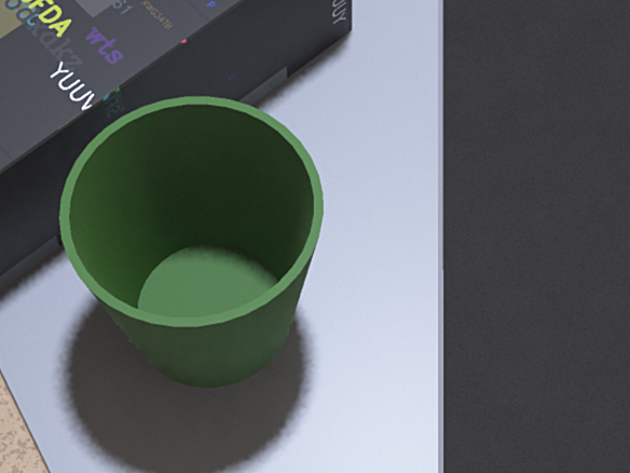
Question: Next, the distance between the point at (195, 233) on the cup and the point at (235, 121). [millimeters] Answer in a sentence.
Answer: Measured point to point, the point at (195, 233) on the cup and the point at (235, 121) are 64mm apart.

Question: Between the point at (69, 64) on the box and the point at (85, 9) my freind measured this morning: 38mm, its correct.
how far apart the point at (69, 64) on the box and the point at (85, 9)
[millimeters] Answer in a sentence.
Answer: The segment joining the point at (69, 64) on the box and the point at (85, 9) has a length of 38mm.

